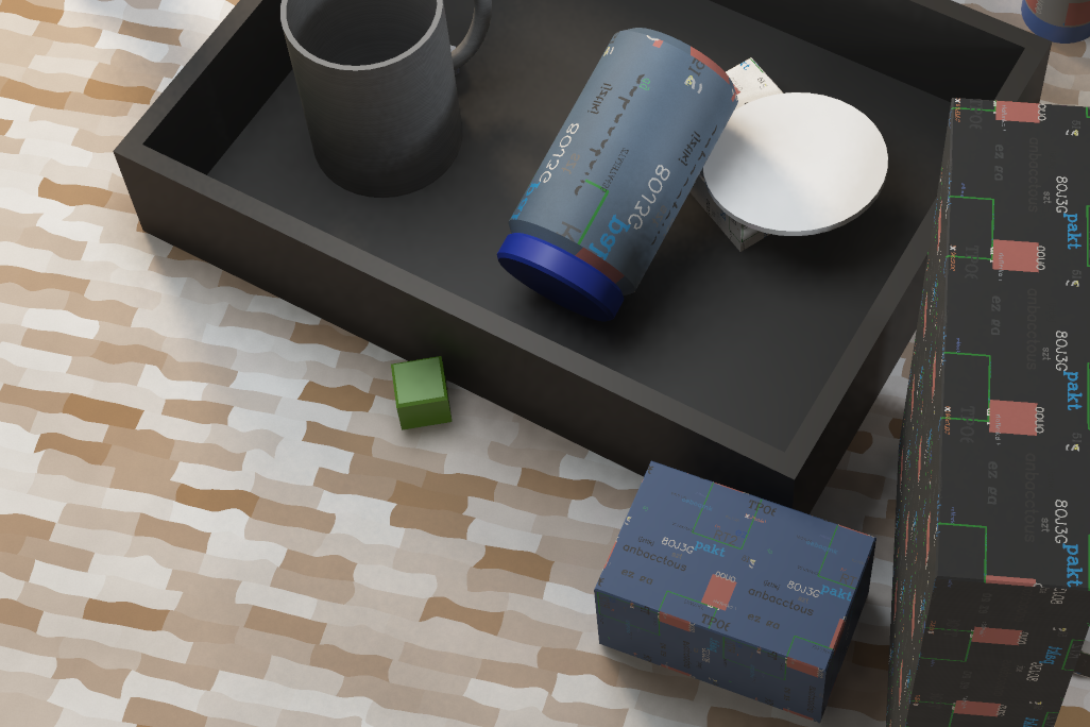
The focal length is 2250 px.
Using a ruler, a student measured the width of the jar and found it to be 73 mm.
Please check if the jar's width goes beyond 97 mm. no
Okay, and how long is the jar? approximately 149 mm
